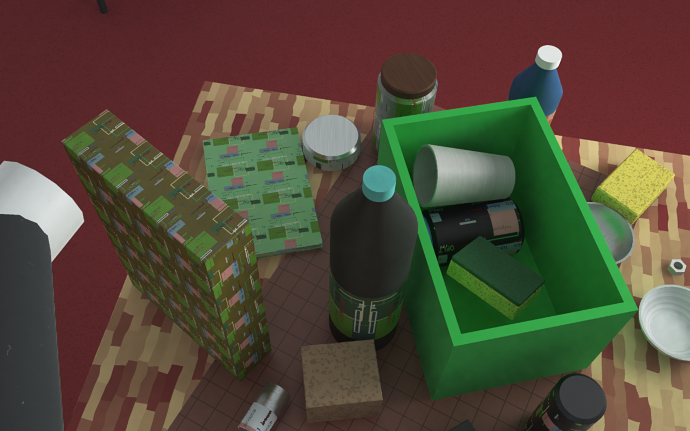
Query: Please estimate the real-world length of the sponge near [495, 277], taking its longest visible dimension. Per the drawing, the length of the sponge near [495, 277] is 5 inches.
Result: It's 5 inches.
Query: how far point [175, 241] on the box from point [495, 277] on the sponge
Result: Straight line: 19.2 inches.
